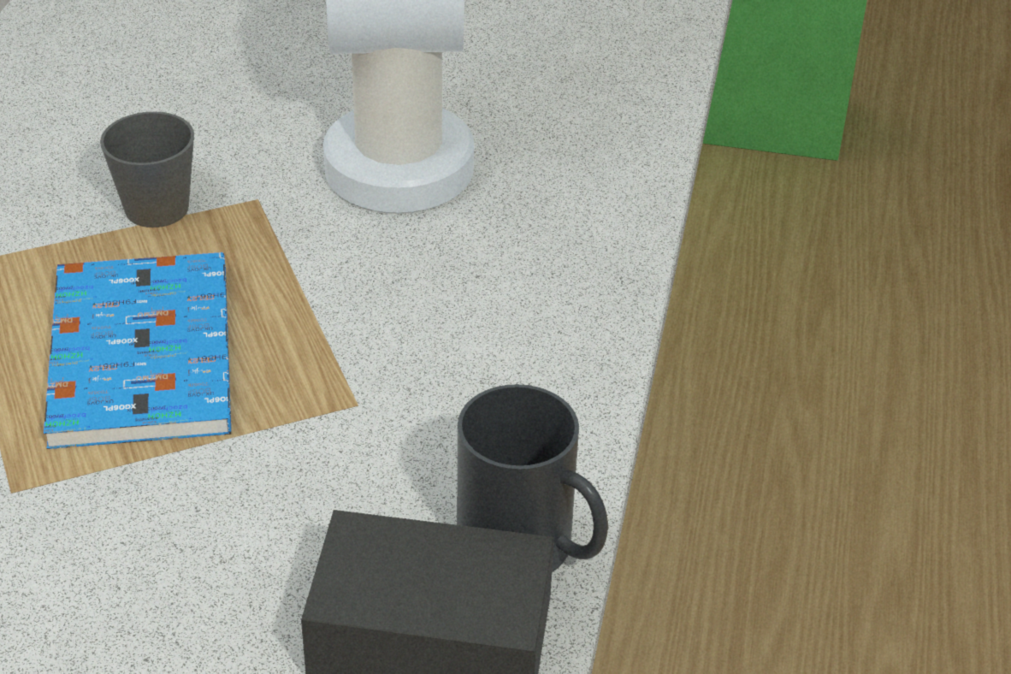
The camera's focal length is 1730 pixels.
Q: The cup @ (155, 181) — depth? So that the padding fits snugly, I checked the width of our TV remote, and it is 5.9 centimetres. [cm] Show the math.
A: Physical size ≈ 6.9 cm
Opposite edges: (109, 169), (191, 169)
Size in the image = 191 - 109 = 82 px
Depth = focal length × physical size / size in the image = 1730 × 6.9 / 82 = 145.6 cm
